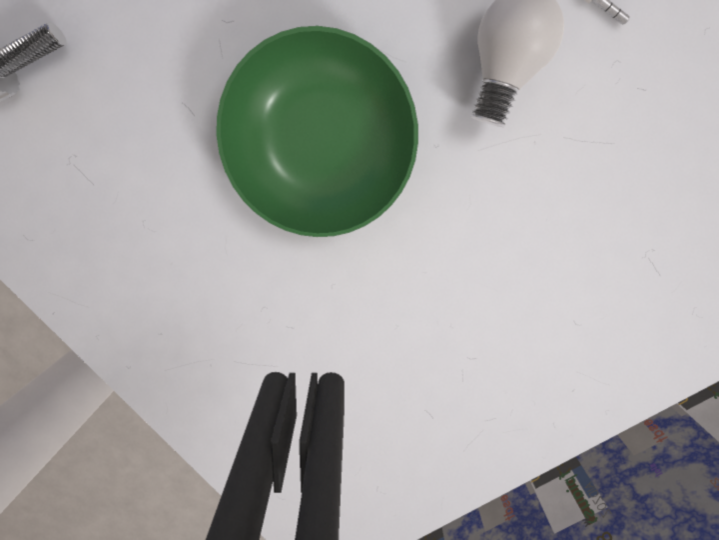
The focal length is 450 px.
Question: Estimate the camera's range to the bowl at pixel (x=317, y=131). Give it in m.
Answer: 0.345 m

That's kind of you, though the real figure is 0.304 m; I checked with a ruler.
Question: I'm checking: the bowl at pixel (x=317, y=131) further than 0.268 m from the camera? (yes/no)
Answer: yes

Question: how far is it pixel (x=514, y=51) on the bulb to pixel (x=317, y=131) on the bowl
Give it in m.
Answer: 0.129 m

